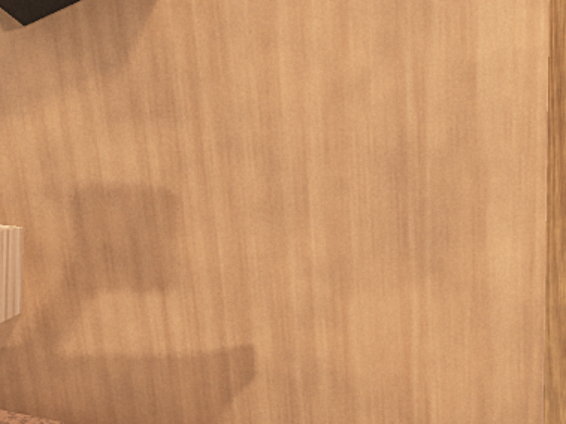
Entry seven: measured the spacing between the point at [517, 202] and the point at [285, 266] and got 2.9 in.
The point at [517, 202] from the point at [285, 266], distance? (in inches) 2.9 in.
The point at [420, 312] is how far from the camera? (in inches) 5.5 in.
